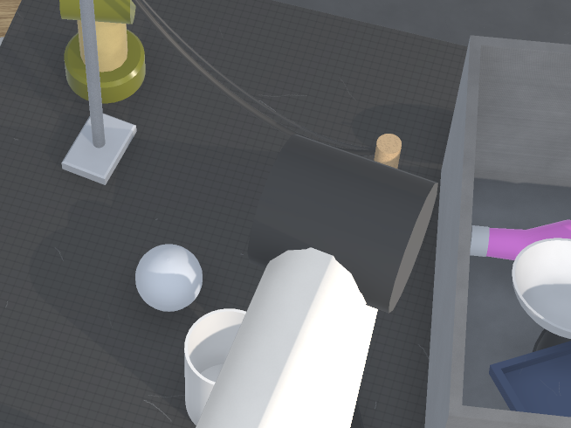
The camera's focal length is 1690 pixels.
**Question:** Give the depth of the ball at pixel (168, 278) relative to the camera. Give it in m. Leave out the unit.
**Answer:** 1.64

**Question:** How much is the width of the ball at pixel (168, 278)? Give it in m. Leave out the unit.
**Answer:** 0.06

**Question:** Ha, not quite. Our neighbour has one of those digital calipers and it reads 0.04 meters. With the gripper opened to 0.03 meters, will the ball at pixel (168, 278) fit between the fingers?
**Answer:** No

